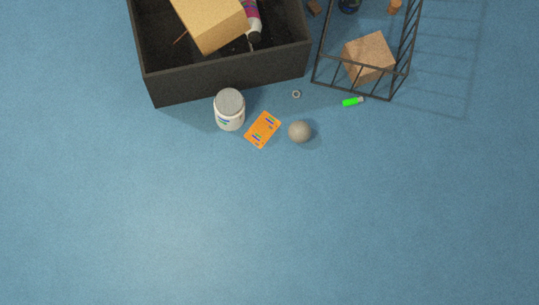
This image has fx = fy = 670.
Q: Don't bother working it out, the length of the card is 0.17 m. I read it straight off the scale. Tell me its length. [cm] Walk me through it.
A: Actual size = 17.0 cm, as given
Answer: 17.0 cm
